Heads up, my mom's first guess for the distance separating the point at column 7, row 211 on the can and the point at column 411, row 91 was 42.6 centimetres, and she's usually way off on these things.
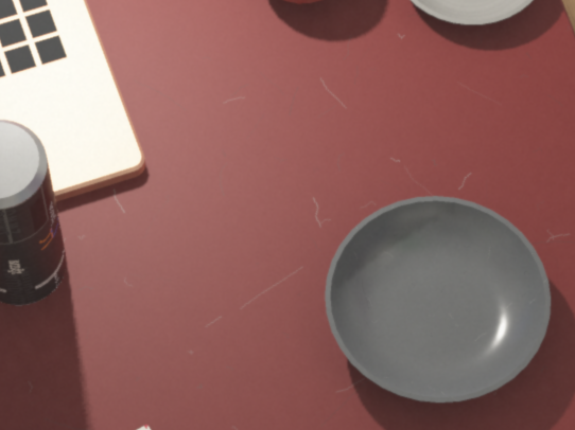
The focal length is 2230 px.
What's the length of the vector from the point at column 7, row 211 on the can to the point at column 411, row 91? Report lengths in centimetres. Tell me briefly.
Close to 29.1 centimetres.

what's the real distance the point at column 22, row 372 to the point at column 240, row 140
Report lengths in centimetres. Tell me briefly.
Around 19.2 centimetres, point to point.

